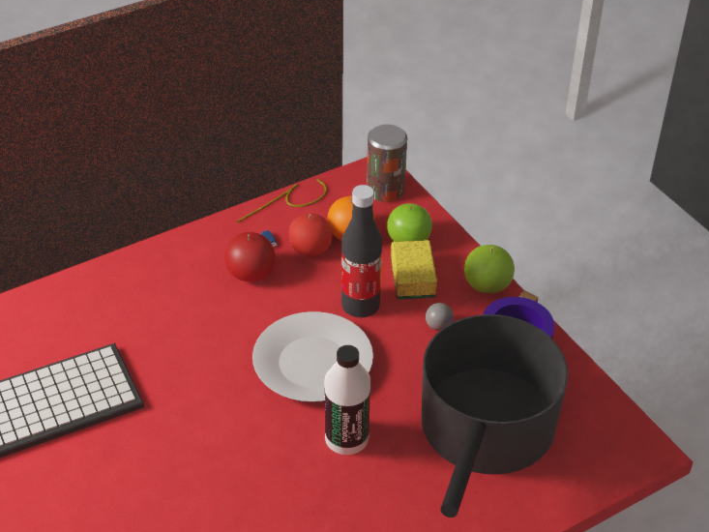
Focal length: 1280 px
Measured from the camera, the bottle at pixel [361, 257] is 1.9 m away.
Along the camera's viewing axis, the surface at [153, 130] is 2.2 m out.
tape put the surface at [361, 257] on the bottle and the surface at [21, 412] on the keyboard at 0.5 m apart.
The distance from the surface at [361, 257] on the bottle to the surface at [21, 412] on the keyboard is 0.5 m.
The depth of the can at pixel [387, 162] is 2 m.
